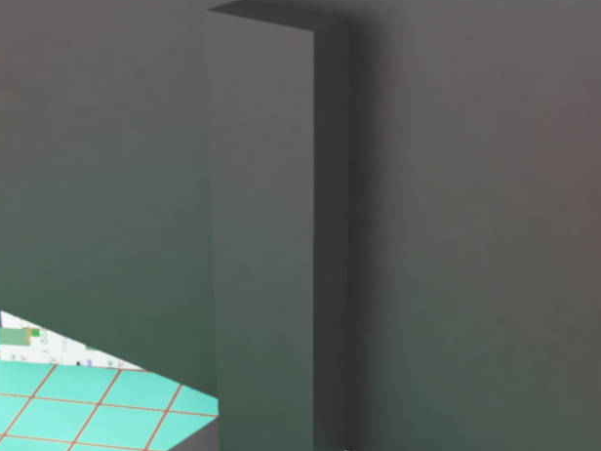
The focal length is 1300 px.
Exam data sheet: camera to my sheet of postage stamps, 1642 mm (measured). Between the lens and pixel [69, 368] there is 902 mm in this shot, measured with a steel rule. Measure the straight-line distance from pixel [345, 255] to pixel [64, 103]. Measured in 3D, the distance from pixel [345, 255] to pixel [64, 103] is 192 mm.
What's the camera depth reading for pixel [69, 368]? The distance from the camera to pixel [69, 368] is 902 mm.
